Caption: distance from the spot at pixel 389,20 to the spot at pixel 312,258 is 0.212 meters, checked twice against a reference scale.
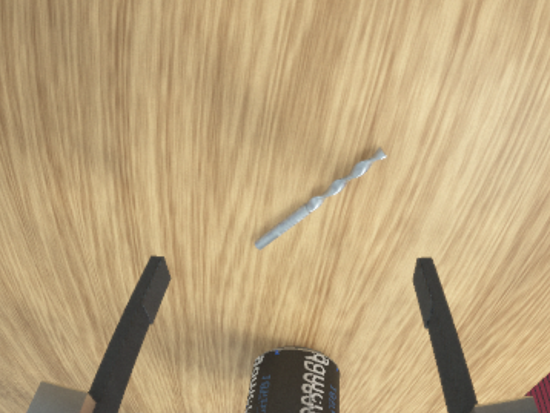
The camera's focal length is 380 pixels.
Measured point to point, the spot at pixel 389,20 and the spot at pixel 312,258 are 0.212 meters apart.
